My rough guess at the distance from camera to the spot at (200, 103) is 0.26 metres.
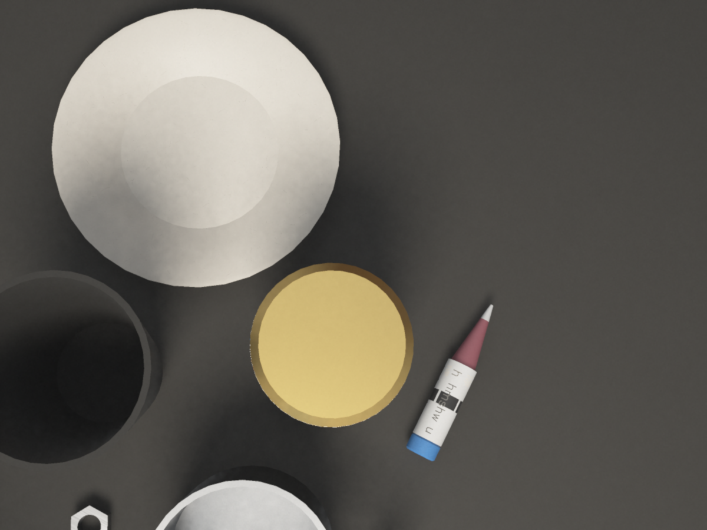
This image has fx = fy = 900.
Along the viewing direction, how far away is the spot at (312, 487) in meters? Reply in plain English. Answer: Depth: 0.5 metres.
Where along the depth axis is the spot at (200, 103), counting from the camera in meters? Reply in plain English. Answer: I'd say 0.52 metres.
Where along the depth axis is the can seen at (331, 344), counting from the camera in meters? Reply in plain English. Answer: Roughly 0.4 metres.
